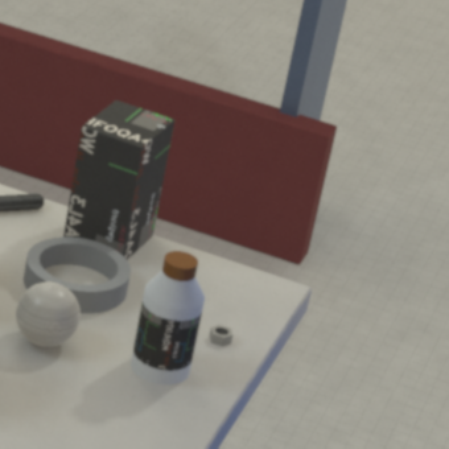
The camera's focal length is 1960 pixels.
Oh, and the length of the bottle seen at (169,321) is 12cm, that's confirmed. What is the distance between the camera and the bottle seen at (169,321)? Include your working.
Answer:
Real span = 12.0 cm, as given
Edges: (157, 382), (182, 252)
Span in the image = √((182 − 157)² + (382 − 252)²) = 132 px
Distance = focal length × real span / span in the image = 1960 × 12.0 / 132 = 178.2 cm
